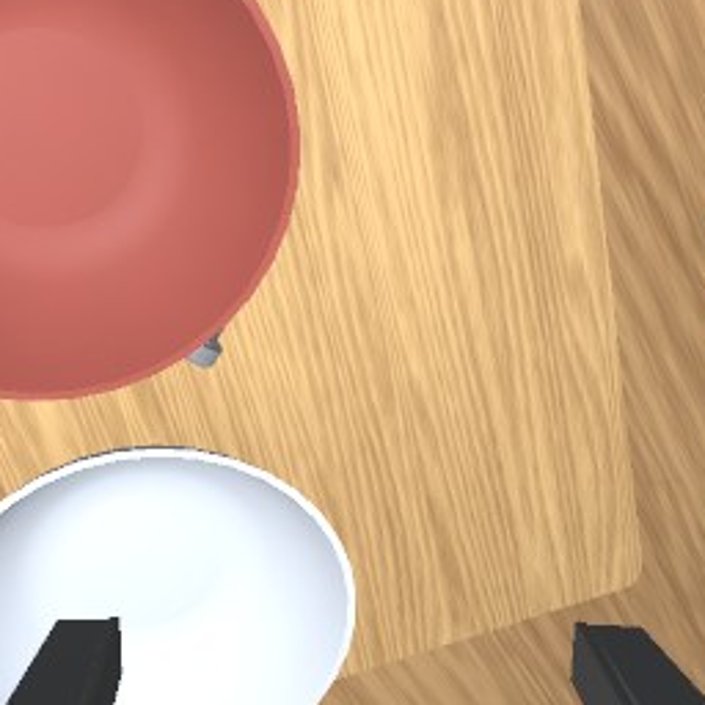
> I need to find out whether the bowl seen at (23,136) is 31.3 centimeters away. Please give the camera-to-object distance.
30.5 centimeters
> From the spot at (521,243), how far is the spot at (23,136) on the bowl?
18.5 centimeters
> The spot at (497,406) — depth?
40.3 centimeters
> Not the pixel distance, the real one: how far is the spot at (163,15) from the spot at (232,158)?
4.9 centimeters
